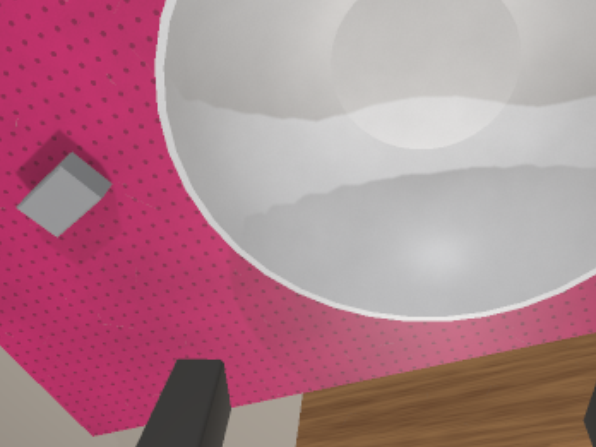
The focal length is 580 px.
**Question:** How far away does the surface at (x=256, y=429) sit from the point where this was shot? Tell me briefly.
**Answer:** Approximately 1.66 metres.

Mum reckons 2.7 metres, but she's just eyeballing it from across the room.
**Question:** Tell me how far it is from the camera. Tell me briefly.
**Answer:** It's 1.66 metres away.

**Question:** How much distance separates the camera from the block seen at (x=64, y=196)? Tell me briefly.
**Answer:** 0.287 metres, roughly.

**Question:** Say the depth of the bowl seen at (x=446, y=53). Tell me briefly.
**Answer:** Somewhere near 0.232 metres.

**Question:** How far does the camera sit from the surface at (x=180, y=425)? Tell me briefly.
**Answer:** It's 0.112 metres away.

